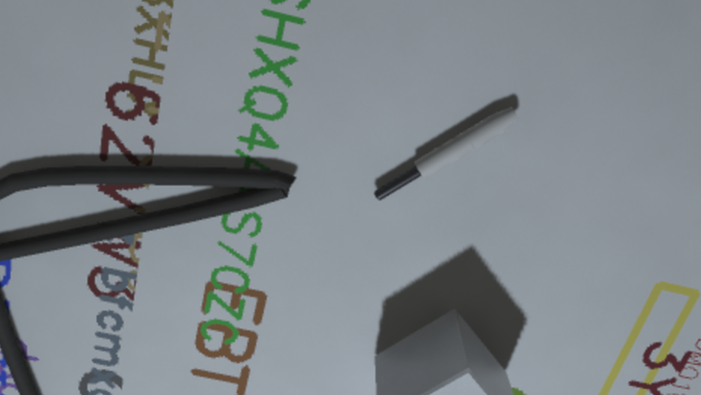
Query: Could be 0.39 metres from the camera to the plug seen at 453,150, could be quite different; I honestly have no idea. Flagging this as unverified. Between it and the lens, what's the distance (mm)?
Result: Roughly 230 millimeters from the viewpoint.
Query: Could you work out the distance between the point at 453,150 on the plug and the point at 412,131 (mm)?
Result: Around 15 millimeters.
